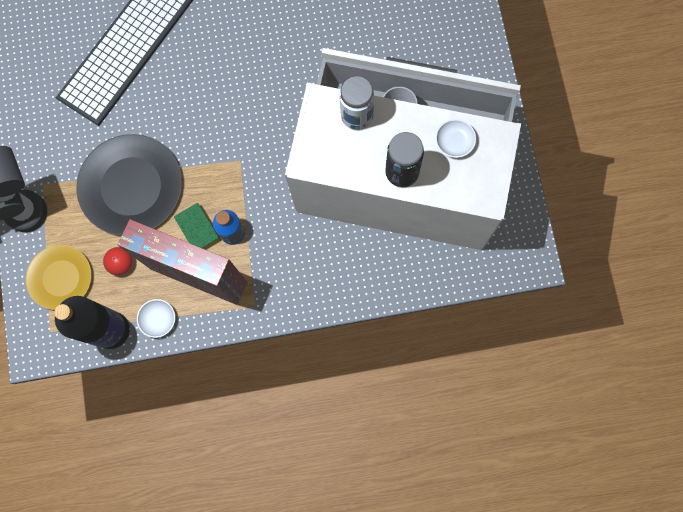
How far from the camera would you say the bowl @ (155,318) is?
1.88 m
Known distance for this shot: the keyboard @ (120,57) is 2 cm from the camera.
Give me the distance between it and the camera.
Roughly 2 m. The 2 cm figure must have the wrong number or unit.
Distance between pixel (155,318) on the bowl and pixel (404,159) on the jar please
0.74 m
